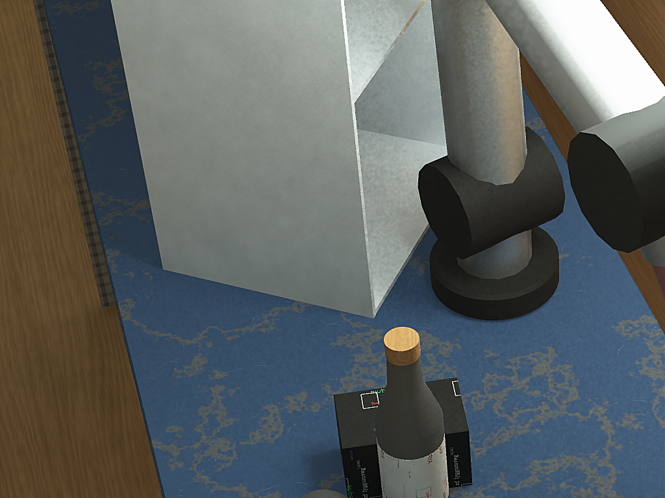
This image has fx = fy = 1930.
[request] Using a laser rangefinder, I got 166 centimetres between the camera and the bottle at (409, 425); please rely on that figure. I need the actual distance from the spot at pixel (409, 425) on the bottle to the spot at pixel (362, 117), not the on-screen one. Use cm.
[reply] Straight line: 64 centimetres.
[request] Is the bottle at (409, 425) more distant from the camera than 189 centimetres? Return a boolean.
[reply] false
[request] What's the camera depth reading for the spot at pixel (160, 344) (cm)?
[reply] 199 centimetres from the camera.
